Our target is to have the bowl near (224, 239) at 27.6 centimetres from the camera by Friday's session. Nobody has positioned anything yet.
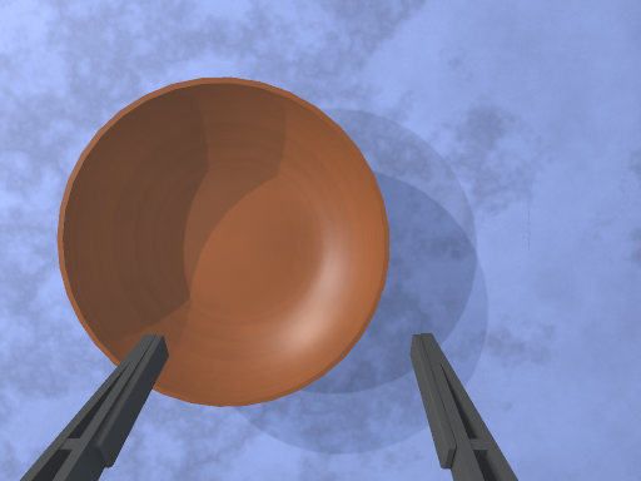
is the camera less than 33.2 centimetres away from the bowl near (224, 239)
yes
